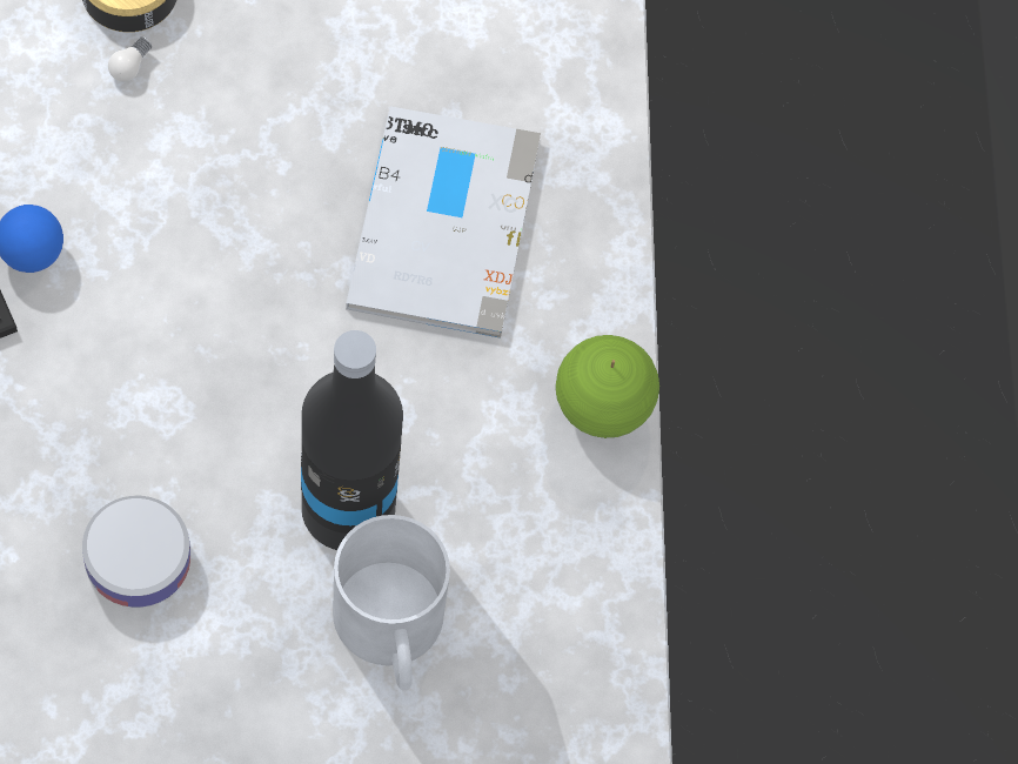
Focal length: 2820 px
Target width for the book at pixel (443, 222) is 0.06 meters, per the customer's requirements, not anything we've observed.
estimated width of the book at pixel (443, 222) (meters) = 0.13
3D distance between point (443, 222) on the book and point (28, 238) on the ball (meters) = 0.35
